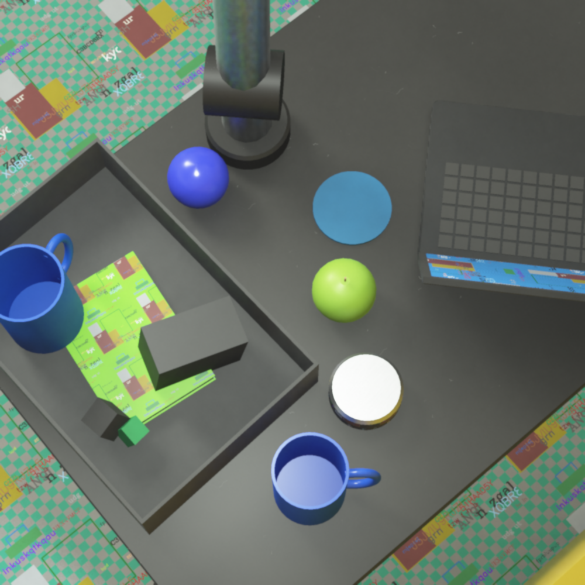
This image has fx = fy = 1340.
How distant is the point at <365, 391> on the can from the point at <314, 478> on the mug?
0.11 m
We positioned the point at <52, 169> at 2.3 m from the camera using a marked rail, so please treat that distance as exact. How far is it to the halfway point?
1.15 m
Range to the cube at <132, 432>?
1.48 m
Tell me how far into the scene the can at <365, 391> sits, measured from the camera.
1.5 m
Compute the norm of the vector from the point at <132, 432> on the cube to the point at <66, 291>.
0.17 m
